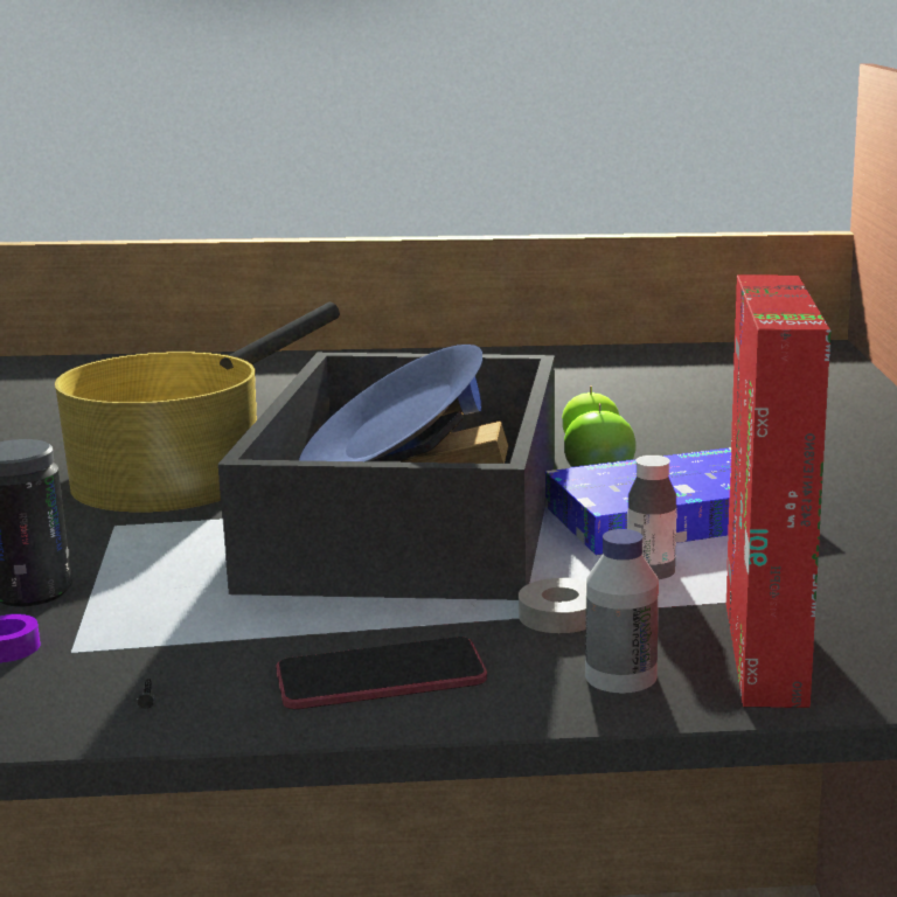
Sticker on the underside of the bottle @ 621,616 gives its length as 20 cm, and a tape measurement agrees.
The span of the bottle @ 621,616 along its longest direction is 20 cm.
